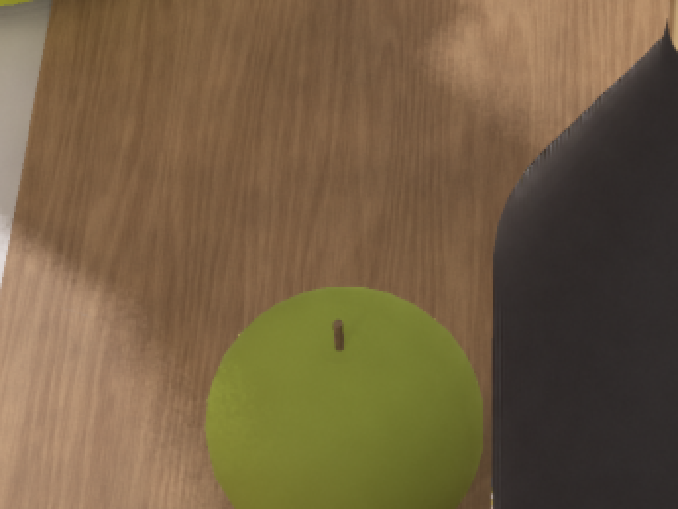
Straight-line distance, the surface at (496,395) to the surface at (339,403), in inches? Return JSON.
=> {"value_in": 6.5}
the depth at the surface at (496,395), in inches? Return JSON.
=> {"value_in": 19.9}
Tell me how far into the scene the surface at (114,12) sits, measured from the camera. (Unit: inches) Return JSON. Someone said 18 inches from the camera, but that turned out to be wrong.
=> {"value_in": 33.8}
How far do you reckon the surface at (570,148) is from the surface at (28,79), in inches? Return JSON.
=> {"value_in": 15.9}
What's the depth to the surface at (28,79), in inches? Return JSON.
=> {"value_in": 33.2}
